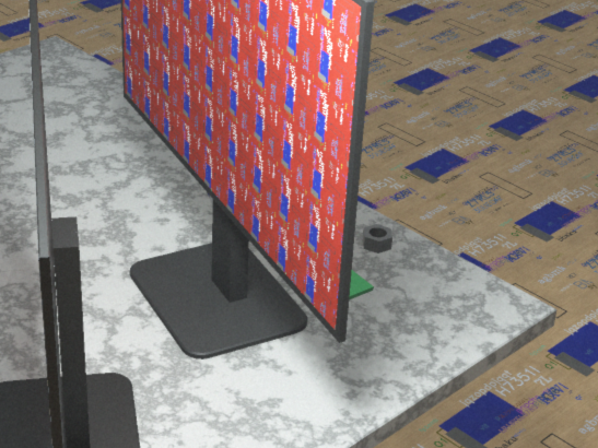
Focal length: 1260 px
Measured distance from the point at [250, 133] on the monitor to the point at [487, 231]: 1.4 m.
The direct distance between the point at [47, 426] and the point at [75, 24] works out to 2.21 m.
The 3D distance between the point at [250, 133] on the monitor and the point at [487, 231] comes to 1.4 m.
